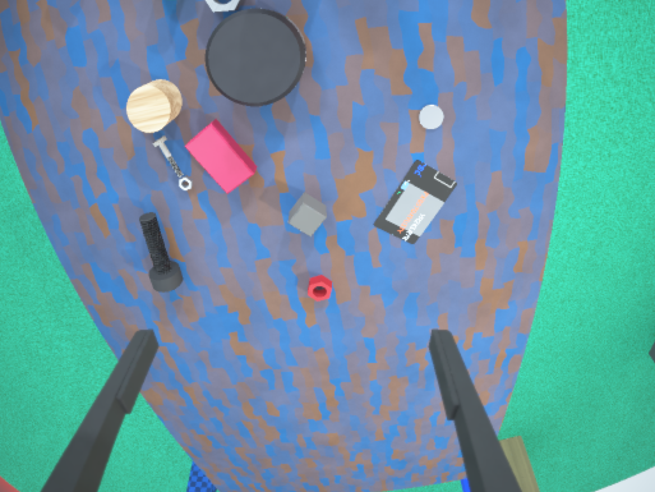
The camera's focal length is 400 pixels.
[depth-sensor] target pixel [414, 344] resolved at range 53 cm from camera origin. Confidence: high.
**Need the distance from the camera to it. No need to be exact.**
53 cm

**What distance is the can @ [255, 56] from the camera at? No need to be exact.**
About 30 cm

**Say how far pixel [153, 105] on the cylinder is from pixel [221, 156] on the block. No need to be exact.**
About 8 cm

